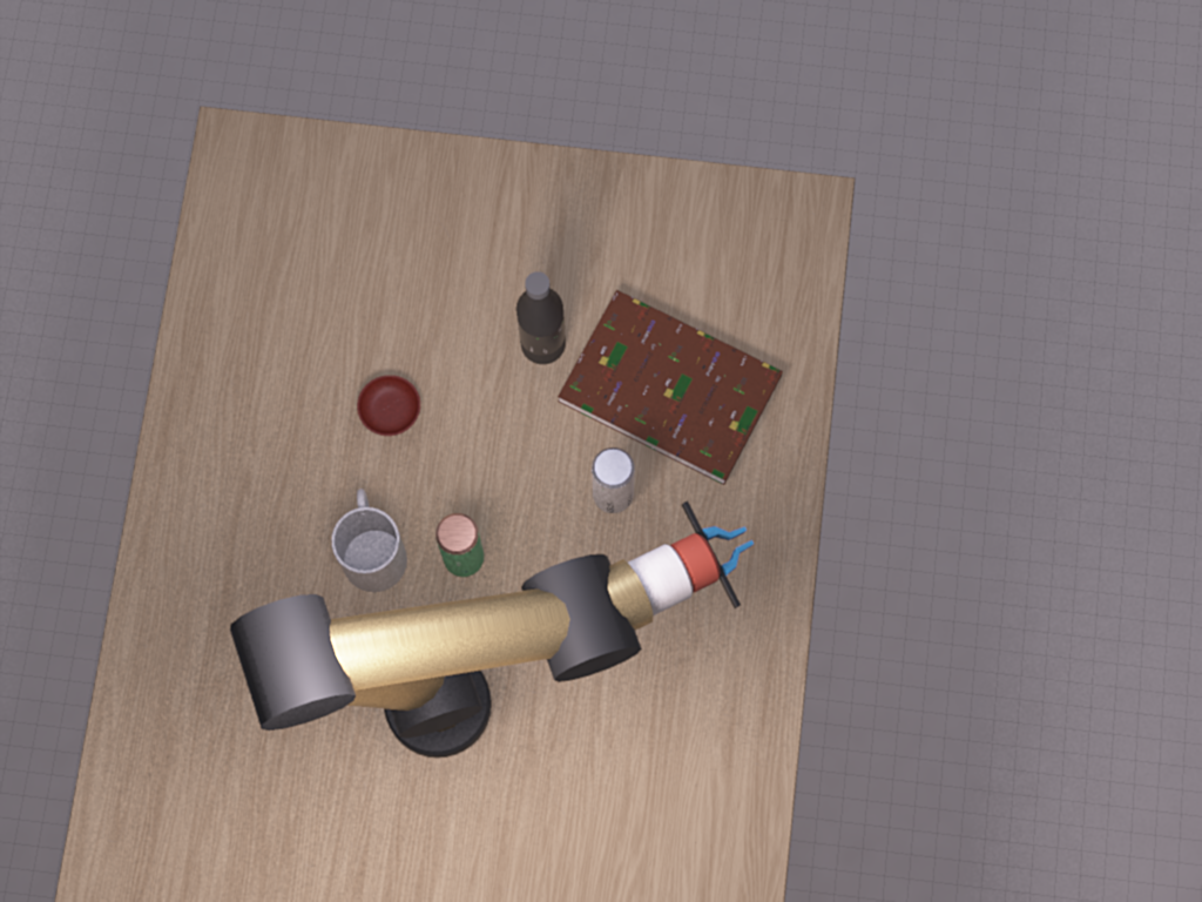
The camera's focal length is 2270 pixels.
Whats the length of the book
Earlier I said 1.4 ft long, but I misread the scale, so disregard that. 0.8 ft
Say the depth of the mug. 9.6 ft
